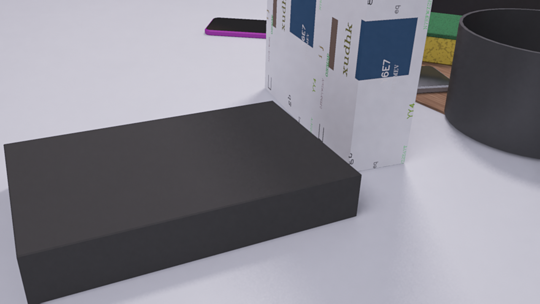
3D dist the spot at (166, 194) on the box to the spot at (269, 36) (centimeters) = 28.6
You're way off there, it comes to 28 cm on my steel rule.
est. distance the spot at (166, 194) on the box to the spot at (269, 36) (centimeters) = 28
